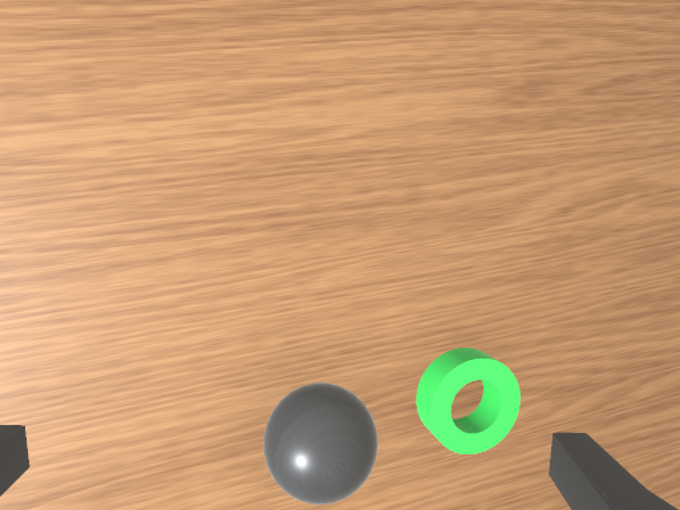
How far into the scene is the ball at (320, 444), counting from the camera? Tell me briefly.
Looks like 22.6 cm.
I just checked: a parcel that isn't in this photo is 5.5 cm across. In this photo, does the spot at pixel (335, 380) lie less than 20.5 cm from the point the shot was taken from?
no
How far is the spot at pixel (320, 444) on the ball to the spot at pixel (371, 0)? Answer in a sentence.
They're about 21.7 cm apart.
